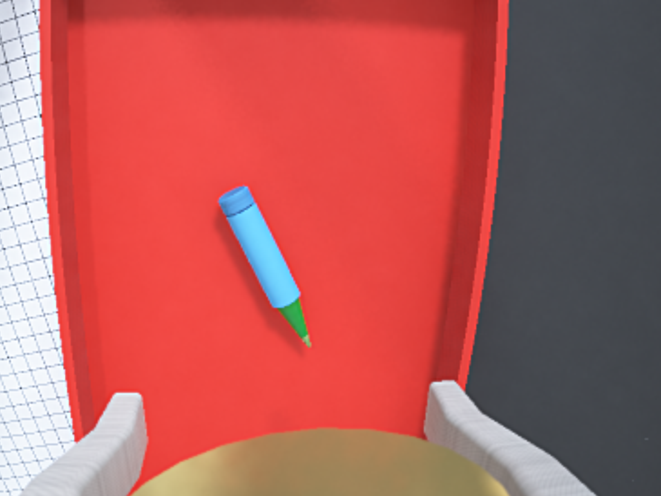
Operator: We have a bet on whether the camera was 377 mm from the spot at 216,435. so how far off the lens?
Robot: 323 mm
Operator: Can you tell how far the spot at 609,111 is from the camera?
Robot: 308 mm
